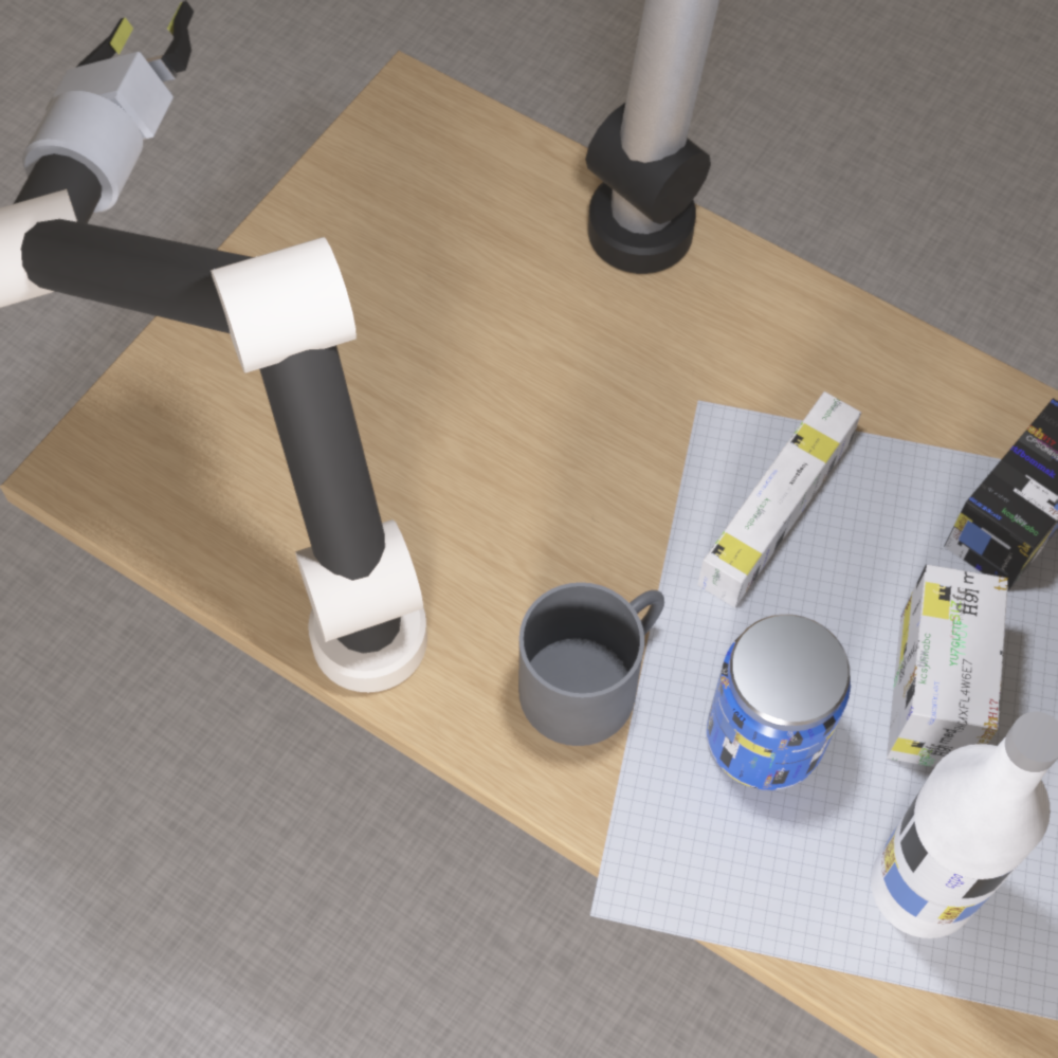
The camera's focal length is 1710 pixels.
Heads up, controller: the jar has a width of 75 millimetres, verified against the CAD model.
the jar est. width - 75 millimetres
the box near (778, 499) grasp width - 35 millimetres
